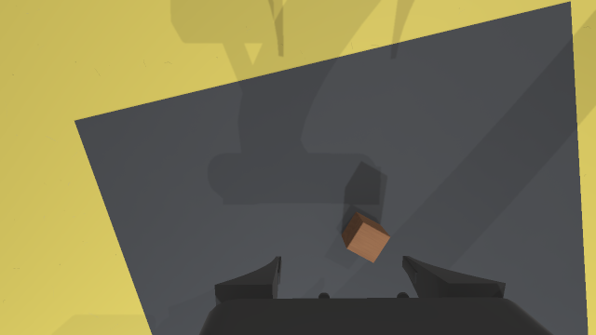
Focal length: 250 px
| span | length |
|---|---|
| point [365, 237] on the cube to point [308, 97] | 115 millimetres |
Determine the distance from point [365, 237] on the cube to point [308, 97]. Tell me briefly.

I get 115 millimetres.

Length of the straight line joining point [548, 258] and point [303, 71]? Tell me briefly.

It comes to 260 millimetres.

